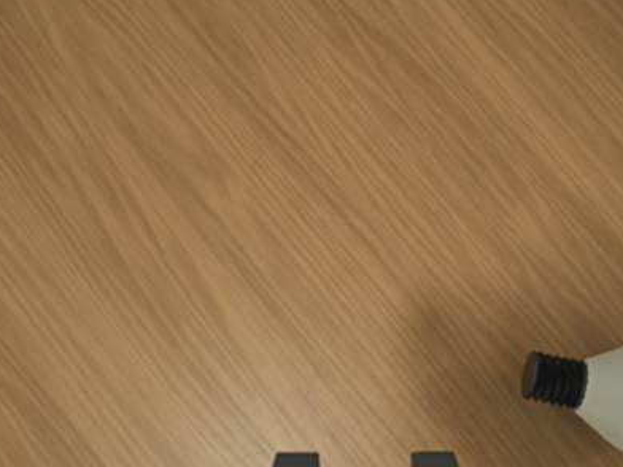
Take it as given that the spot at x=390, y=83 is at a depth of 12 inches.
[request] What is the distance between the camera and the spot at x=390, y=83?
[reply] 12 inches, as you mentioned.
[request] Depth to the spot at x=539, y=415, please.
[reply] Depth: 10.6 inches.
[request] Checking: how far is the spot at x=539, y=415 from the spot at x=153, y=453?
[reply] 7 inches
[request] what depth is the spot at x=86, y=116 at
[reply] It's 12.6 inches away.
